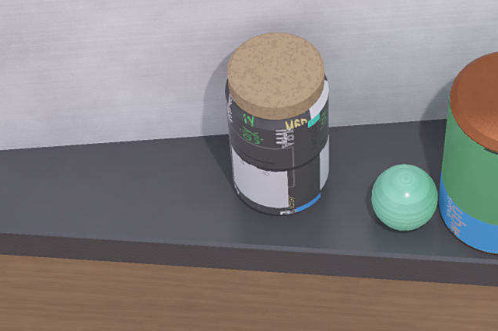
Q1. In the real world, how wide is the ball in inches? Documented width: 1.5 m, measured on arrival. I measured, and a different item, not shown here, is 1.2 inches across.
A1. I think there's been a mix-up: it looks like 1.5 inches, not 1.5 m.

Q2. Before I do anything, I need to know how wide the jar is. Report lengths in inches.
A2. Approx. 2.3 inches.

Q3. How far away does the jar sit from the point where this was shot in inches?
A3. Approx. 31 inches.

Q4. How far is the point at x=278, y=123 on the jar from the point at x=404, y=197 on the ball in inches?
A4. Approx. 3.7 inches.

